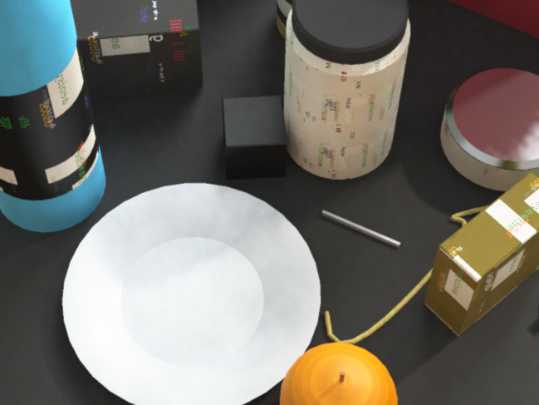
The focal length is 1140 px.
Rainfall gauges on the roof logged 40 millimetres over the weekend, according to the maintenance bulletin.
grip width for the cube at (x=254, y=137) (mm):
40
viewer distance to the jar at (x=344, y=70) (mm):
674
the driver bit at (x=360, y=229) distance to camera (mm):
748
